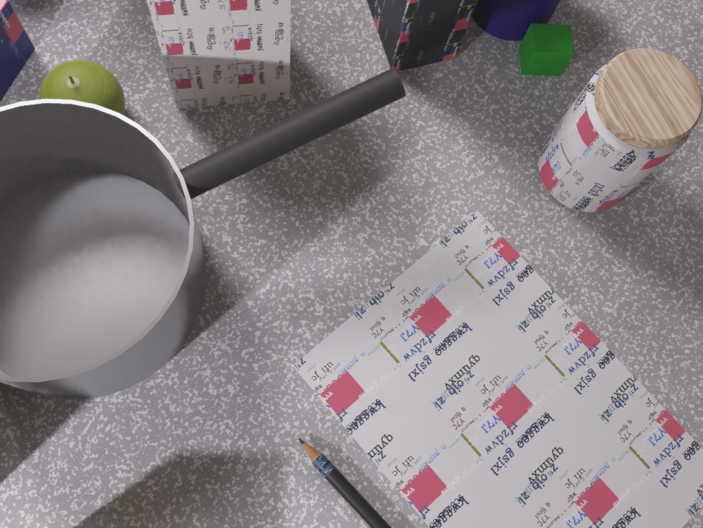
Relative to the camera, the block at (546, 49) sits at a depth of 26.6 in.
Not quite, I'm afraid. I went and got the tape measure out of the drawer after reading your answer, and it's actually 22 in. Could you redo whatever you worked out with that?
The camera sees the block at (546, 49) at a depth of 22 in.
